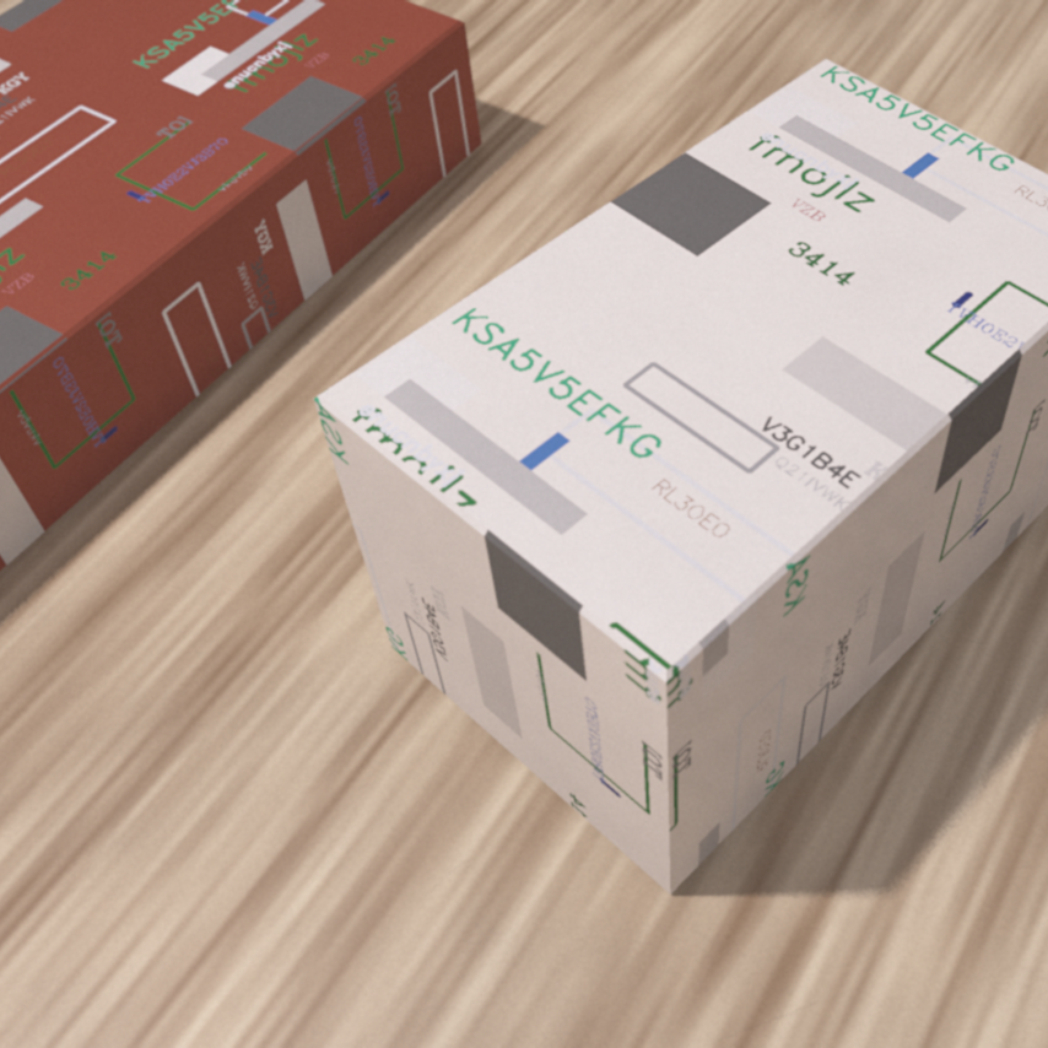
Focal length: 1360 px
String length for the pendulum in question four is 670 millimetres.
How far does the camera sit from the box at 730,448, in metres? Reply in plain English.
The box at 730,448 sits 0.19 meters from the camera.
